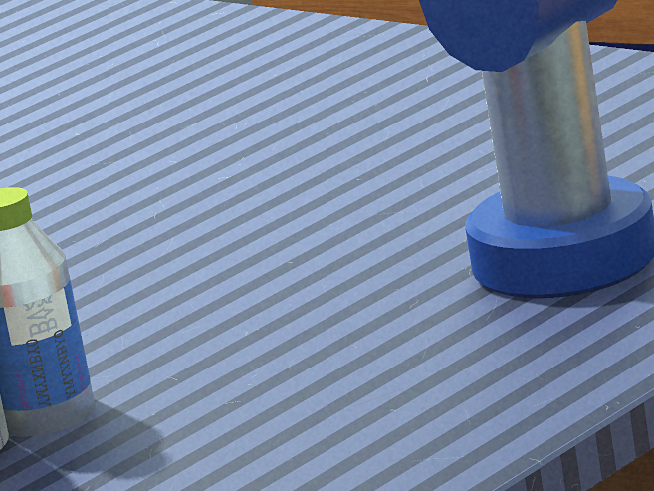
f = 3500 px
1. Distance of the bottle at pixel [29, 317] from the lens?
The camera is 1.83 m from the bottle at pixel [29, 317].
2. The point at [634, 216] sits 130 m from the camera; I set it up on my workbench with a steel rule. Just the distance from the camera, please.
Roughly 1.92 m. The 130 m figure must have the wrong number or unit.
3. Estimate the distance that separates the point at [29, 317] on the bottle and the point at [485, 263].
I get 0.27 m.
